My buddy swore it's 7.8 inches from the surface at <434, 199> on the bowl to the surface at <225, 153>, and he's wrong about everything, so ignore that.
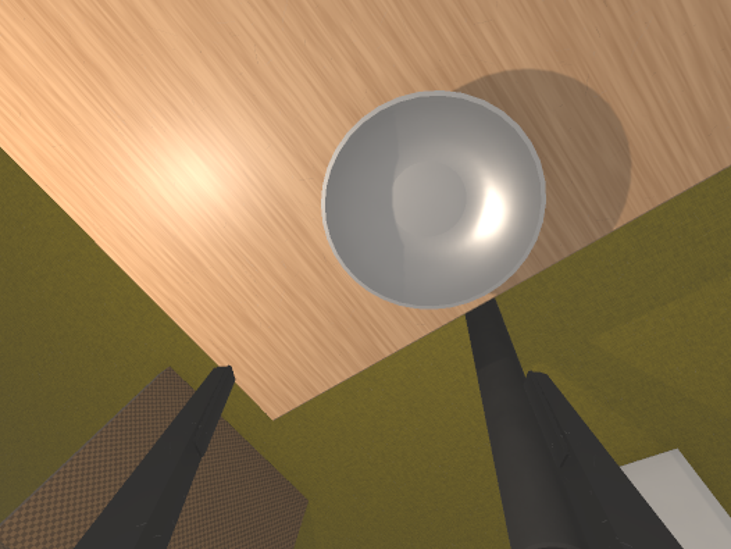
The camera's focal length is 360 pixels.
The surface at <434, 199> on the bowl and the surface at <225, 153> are 7.2 inches apart.
